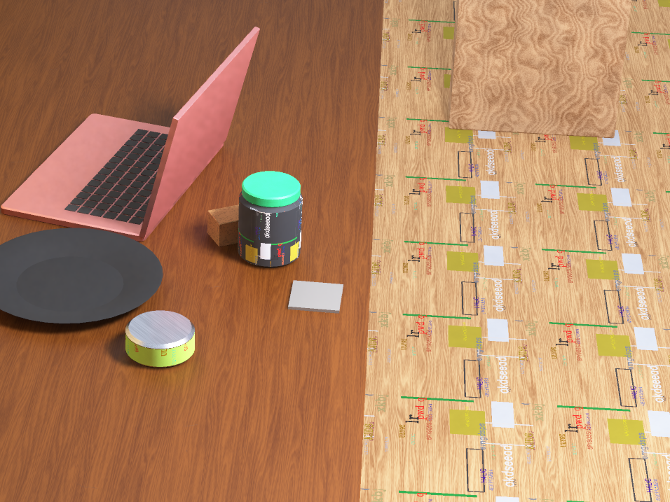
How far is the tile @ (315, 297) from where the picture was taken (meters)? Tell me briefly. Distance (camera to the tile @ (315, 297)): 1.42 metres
It's 1.42 metres away.
